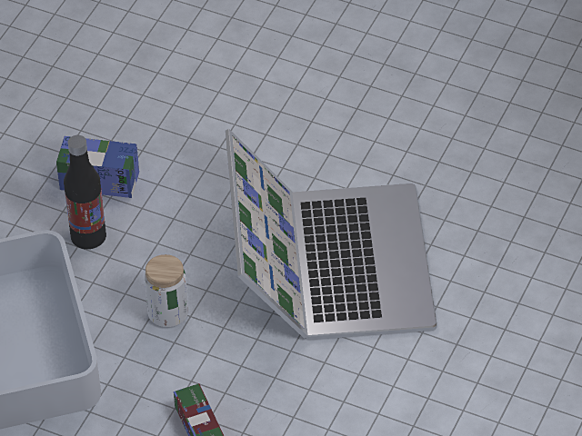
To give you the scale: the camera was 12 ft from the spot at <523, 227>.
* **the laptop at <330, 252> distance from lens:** 11.9 ft.
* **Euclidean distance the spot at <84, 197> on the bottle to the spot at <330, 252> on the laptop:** 1.2 ft.
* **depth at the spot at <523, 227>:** 12 ft.
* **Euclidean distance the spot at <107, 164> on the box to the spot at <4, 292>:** 0.8 ft.
